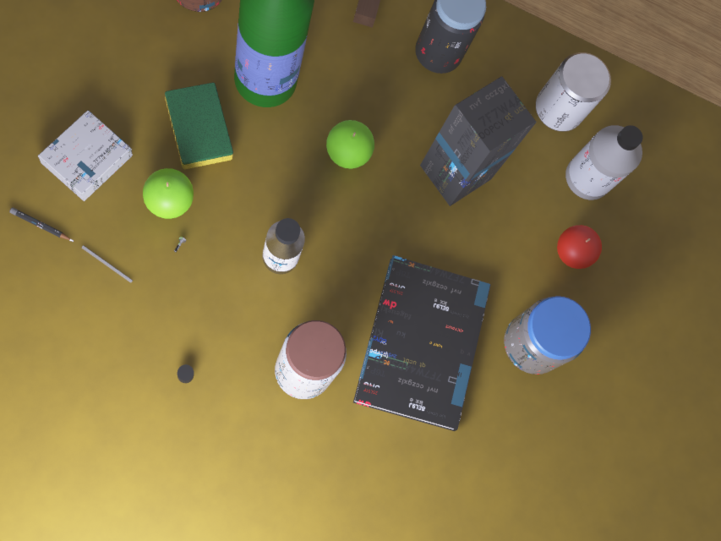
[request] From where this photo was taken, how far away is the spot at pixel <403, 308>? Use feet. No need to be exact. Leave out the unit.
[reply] 4
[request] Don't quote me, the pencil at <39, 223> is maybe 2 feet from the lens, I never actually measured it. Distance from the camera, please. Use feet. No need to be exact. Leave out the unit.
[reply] 4
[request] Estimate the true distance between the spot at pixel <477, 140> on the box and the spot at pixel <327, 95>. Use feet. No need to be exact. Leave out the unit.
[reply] 1
